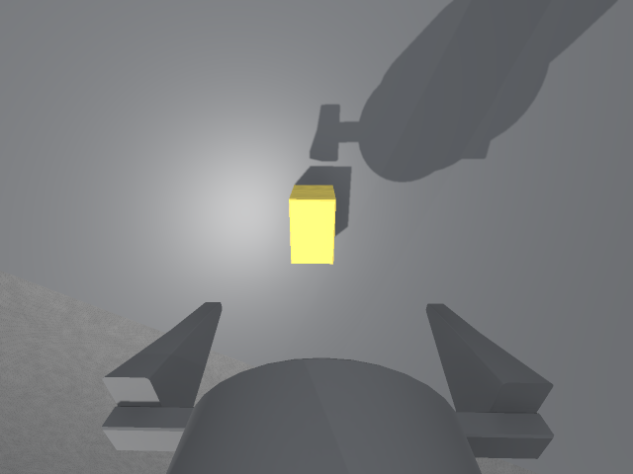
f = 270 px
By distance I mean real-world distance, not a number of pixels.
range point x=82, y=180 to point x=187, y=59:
13.6 cm
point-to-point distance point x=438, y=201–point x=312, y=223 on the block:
11.8 cm
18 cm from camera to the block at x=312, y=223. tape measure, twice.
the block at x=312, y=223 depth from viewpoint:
18 cm
